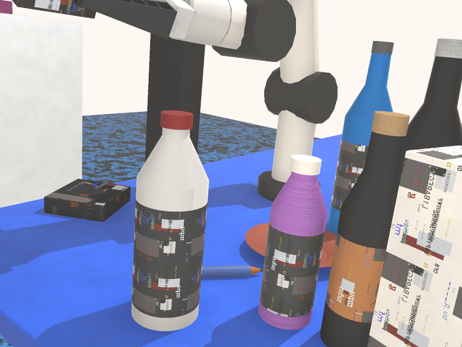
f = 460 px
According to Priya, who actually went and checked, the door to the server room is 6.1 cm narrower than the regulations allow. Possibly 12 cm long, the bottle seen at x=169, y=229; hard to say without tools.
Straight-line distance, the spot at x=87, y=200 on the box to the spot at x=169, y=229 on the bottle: 32.7 cm.
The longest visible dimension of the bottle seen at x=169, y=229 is 21.5 cm.
